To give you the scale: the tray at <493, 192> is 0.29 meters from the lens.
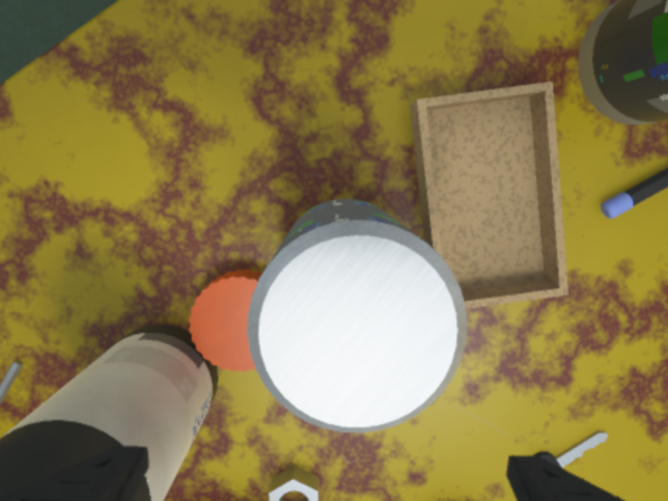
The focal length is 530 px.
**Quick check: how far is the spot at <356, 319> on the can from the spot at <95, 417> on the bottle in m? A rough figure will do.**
0.11 meters.

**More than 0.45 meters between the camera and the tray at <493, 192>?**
No.

